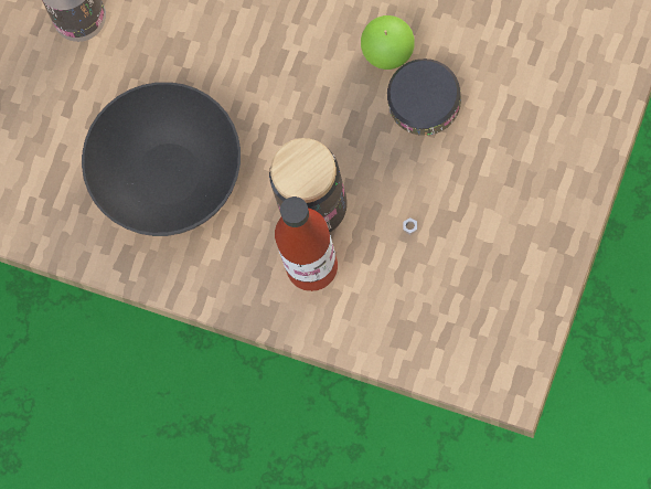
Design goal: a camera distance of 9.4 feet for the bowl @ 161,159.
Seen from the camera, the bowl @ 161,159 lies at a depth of 11.4 feet.
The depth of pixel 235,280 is 11.2 feet.
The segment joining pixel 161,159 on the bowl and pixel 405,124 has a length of 0.9 feet.
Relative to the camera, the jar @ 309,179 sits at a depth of 10.8 feet.
